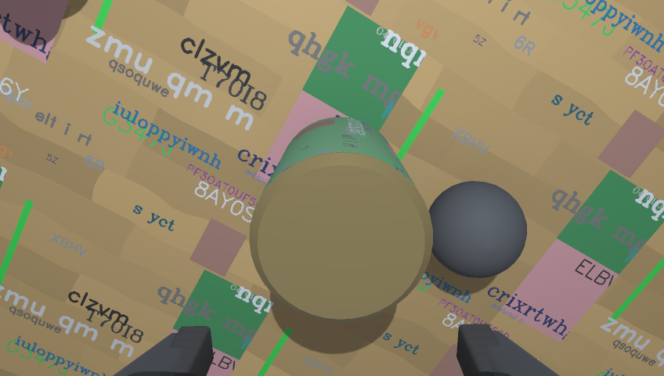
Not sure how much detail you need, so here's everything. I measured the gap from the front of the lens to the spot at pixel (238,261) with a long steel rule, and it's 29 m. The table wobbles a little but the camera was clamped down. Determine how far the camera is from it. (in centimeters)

It looks closer to 29.3 cm, so I'd double-check that 29 m.

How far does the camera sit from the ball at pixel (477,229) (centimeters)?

22.7 cm

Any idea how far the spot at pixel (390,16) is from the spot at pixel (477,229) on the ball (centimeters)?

13 cm

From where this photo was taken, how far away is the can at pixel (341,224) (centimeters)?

16.7 cm

